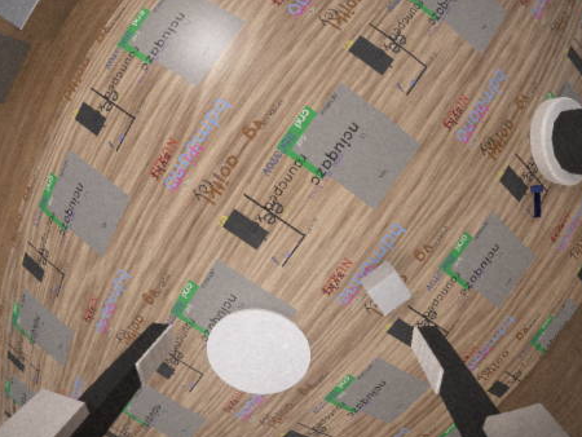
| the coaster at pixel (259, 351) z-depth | 28.5 cm |
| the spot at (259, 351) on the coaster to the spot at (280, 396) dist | 6.5 cm |
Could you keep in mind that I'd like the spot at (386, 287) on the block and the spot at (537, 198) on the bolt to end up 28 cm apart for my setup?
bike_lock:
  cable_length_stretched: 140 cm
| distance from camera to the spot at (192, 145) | 25.4 cm |
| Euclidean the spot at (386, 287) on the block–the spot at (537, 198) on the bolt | 18.1 cm |
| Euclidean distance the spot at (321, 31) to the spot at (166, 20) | 13.6 cm |
